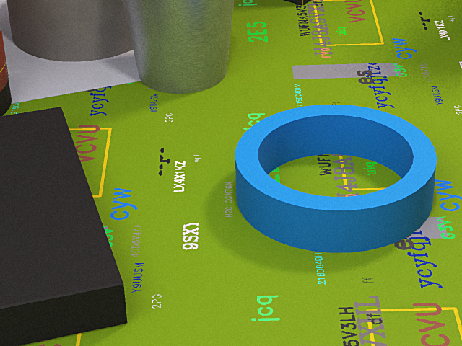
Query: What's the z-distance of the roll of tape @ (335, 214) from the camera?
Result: Its depth is about 21 inches.
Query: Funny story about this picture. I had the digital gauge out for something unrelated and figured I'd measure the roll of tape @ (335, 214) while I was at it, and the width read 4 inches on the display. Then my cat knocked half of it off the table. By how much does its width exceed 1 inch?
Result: Going by the figure you gave, it's 3 inches.
